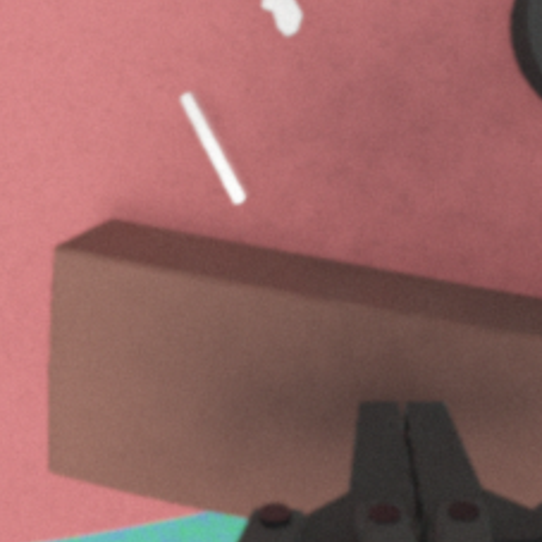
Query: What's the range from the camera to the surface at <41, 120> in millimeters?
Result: Around 170 millimeters
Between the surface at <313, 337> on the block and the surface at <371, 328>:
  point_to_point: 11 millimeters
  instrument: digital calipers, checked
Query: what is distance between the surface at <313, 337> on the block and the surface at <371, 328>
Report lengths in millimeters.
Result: 11 millimeters
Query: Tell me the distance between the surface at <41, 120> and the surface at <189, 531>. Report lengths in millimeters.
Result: Around 121 millimeters
